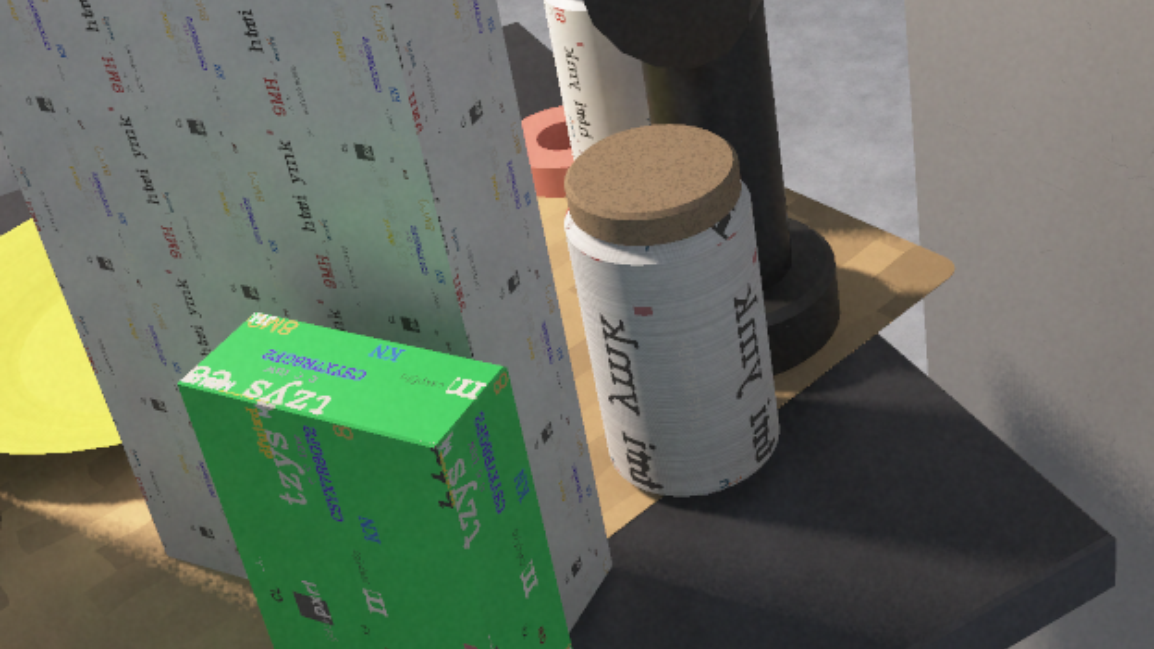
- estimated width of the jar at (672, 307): 2.8 in.
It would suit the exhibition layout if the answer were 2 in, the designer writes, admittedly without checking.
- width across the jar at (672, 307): 2.8 in.
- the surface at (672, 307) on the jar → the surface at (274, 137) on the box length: 6.7 in.
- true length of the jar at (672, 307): 6 in.
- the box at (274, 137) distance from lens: 19.4 in.
